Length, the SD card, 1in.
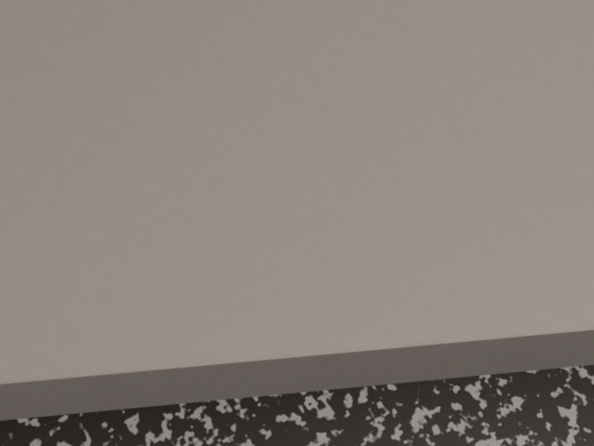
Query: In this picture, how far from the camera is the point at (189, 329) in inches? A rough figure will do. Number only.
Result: 9
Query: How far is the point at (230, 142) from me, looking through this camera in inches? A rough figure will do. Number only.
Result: 10
